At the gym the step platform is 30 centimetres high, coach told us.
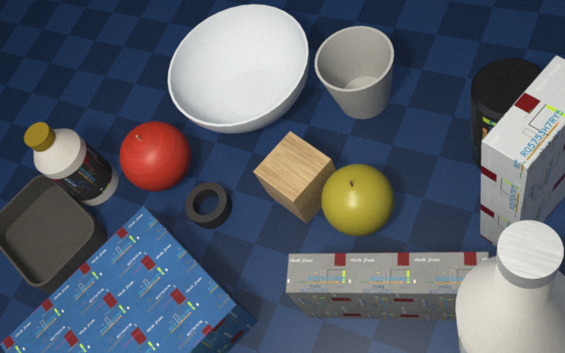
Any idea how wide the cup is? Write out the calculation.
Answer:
Depth: about 66.0 cm
Opposite edges: (315, 68), (391, 75)
Size in pixels = sqrt((391 - 315)^2 + (75 - 68)^2) = 76 px
Focal length: about 620 px
Physical size = depth * size in pixels / focal length = 66.0 * 76 / 620 = 8.1 cm
